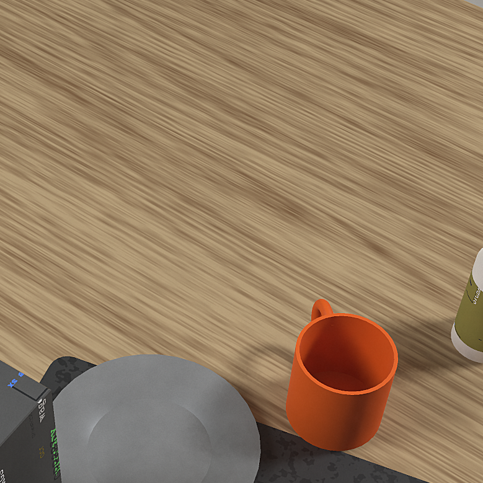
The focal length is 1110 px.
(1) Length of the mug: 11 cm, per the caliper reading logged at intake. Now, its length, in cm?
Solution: 11 cm
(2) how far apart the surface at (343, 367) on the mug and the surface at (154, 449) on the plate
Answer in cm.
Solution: 17.7 cm
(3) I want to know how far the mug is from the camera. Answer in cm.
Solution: 93.1 cm
